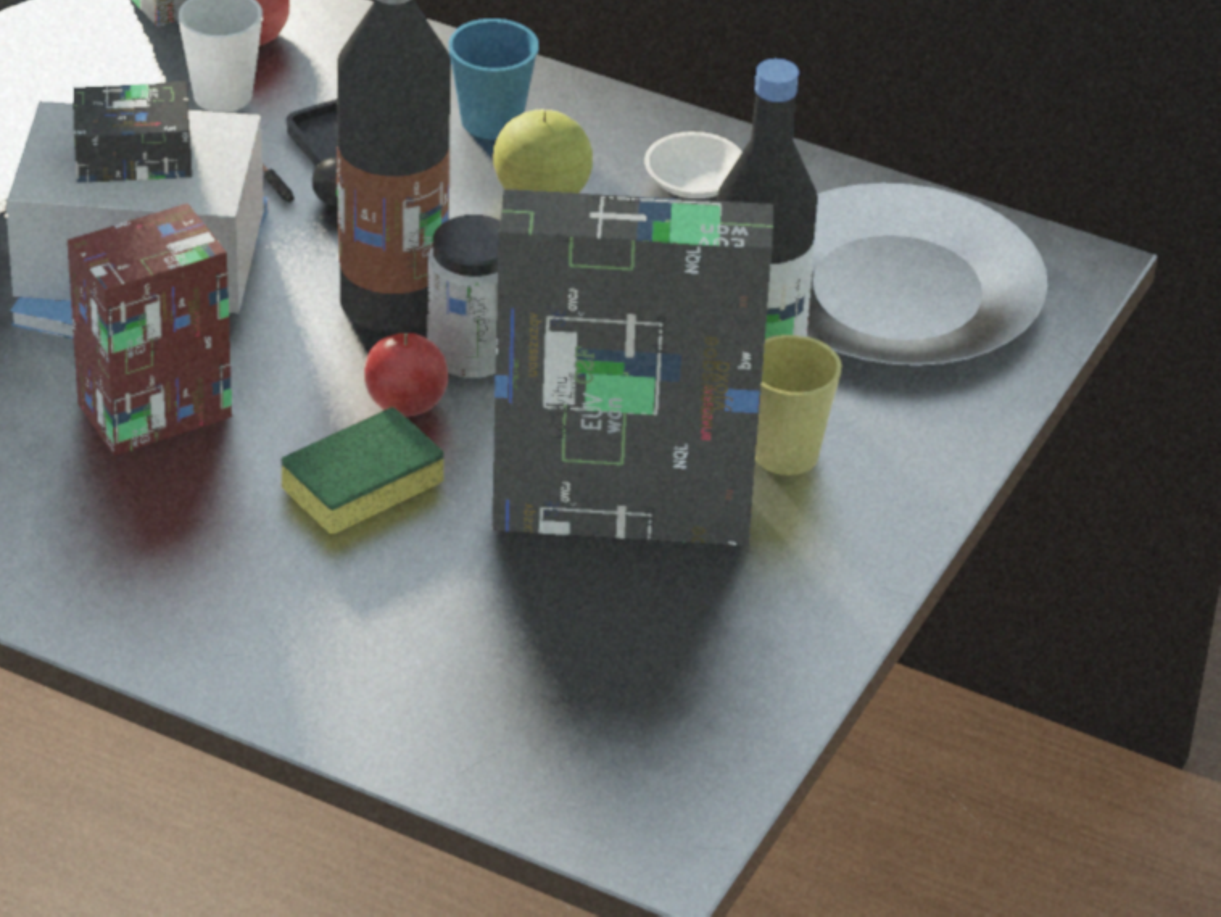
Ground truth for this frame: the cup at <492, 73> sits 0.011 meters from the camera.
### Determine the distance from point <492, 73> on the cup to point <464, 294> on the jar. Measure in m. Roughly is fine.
0.3 meters

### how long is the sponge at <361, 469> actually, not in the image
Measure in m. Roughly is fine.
0.1 meters

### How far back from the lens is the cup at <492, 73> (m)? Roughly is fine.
It looks closer to 3.2 meters, so I'd double-check that 0.011 meters.

